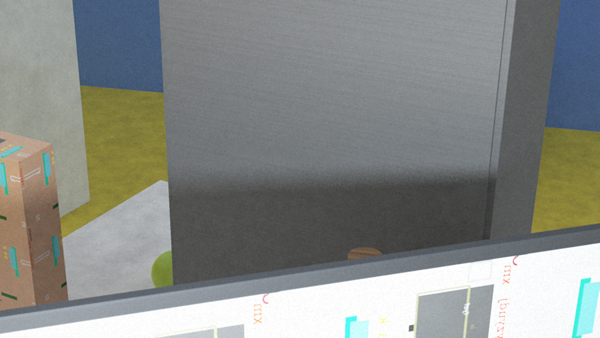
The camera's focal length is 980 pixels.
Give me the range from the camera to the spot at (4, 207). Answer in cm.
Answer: 103 cm
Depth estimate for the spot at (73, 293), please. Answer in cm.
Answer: 134.1 cm
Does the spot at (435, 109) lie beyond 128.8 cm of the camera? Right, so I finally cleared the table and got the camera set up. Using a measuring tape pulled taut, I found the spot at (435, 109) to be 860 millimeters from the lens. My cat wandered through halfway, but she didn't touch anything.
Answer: No
